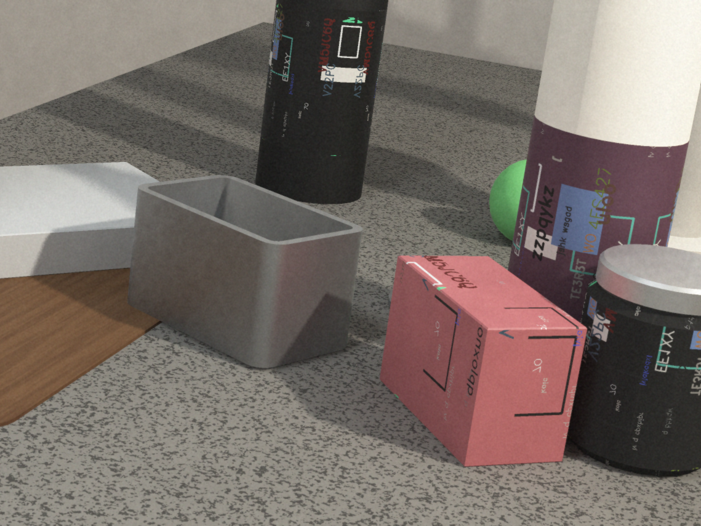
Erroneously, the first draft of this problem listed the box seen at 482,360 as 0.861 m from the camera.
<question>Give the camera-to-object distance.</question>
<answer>0.751 m</answer>
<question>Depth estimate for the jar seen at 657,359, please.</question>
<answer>0.765 m</answer>
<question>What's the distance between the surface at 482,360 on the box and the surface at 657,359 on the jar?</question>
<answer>0.091 m</answer>
